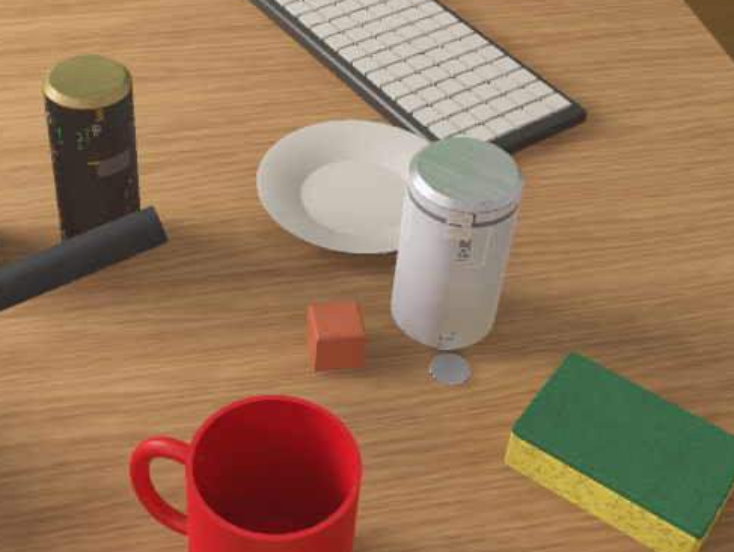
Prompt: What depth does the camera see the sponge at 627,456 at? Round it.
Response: 0.67 m

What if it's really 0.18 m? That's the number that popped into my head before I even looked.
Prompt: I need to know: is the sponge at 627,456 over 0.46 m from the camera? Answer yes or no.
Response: yes

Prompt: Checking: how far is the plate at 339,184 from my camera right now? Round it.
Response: 0.85 m

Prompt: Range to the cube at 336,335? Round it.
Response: 0.71 m

